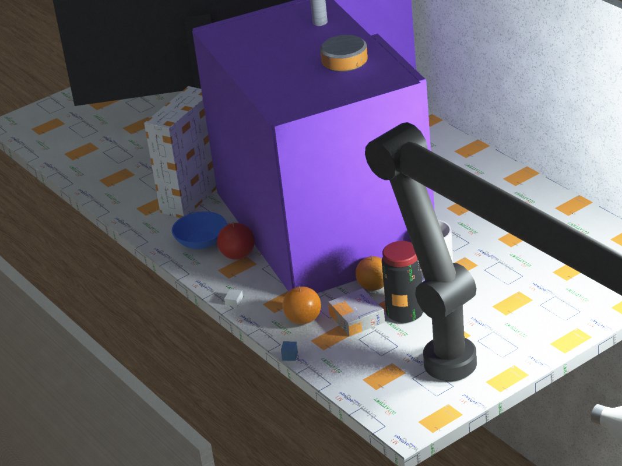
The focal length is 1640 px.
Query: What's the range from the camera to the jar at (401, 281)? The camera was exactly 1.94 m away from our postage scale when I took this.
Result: 2.91 m
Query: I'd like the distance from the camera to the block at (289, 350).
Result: 2.9 m
